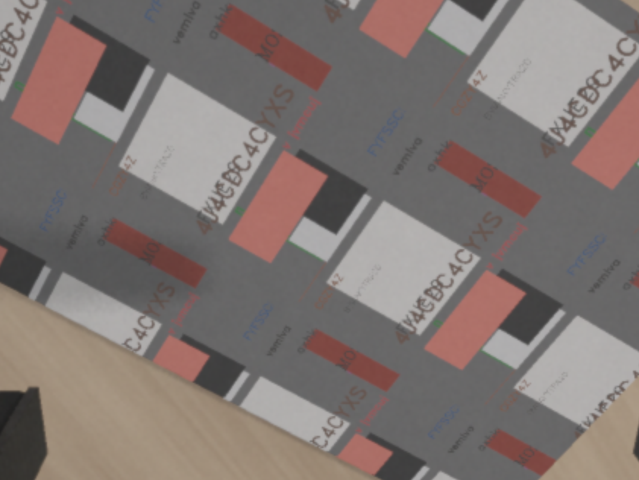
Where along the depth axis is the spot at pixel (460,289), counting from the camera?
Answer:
Approximately 16.3 cm.
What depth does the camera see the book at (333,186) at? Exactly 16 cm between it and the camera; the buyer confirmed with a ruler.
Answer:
16 cm.
